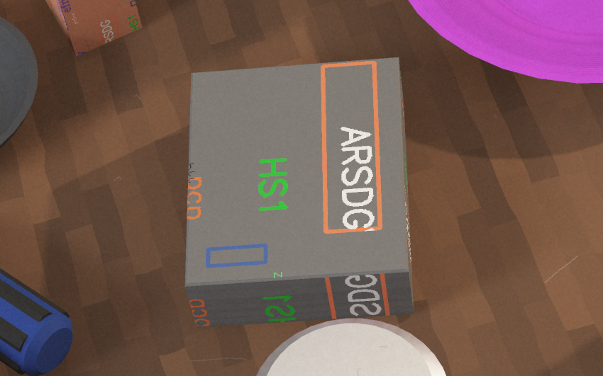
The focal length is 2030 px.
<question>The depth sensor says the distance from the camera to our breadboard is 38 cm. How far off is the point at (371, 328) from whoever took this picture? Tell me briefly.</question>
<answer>Roughly 53.4 cm.</answer>
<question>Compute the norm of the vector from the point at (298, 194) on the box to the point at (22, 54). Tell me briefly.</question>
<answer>The distance is about 13.1 cm.</answer>
